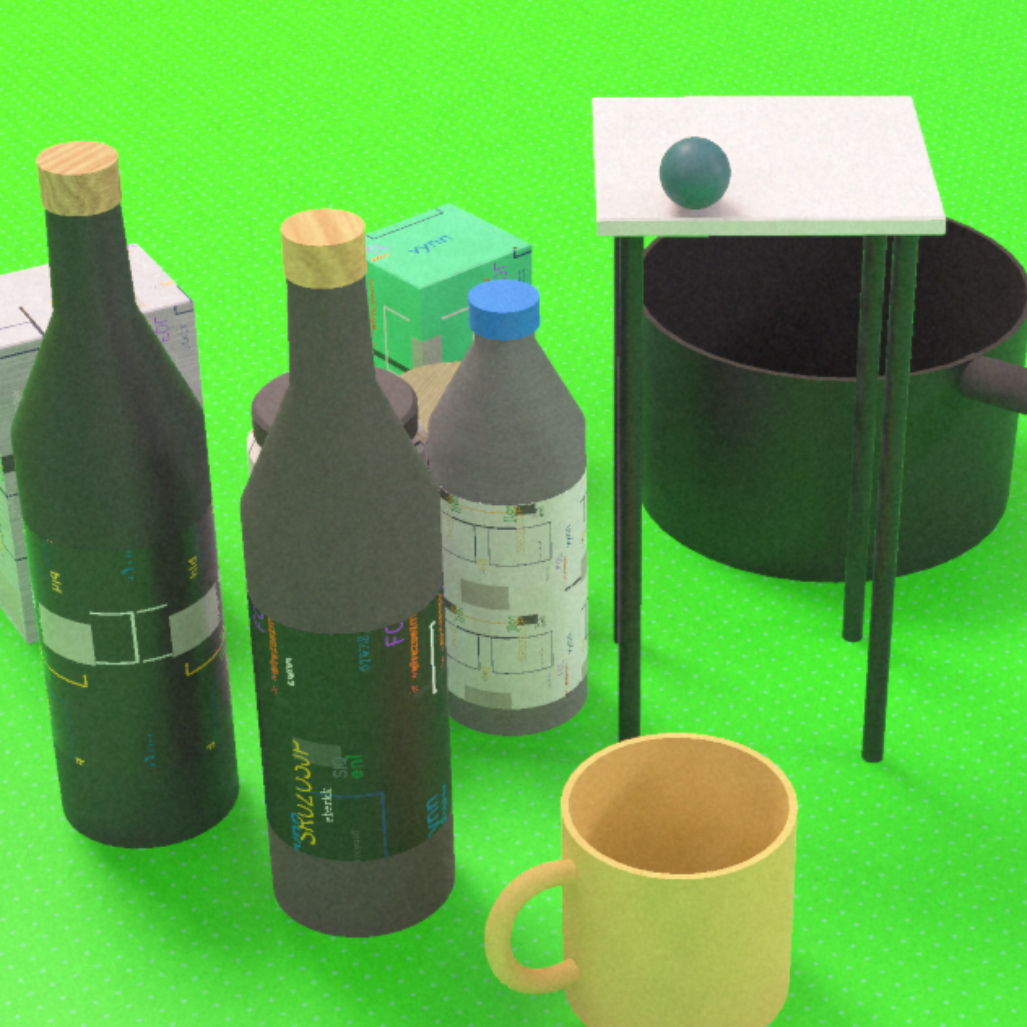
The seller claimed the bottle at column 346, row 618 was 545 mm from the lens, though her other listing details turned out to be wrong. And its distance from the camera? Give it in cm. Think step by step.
Actual span ≈ 7.4 cm
Edges: (246, 578), (443, 568)
Span in the image = √((443 - 246)² + (578 - 568)²) = 197 px
Focal length ≈ 2720 px
Depth = focal length × actual span / span in the image = 2720 × 7.4 / 197 = 102.2 cm
